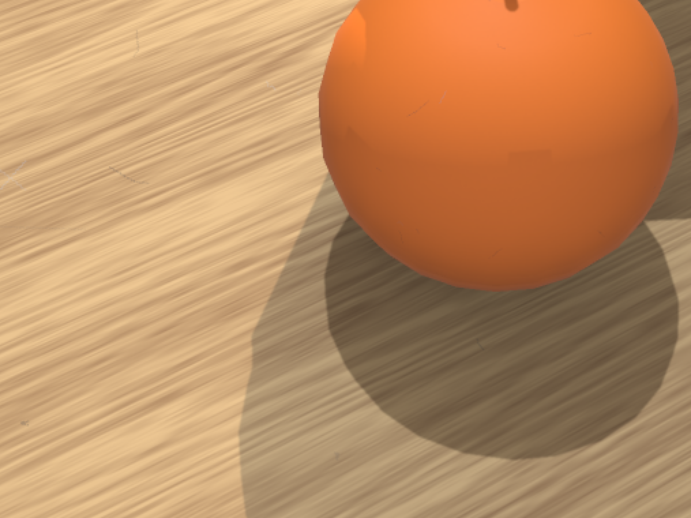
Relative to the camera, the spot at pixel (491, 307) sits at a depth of 0.33 m.
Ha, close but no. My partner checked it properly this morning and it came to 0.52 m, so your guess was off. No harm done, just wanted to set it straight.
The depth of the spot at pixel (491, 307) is 0.52 m.
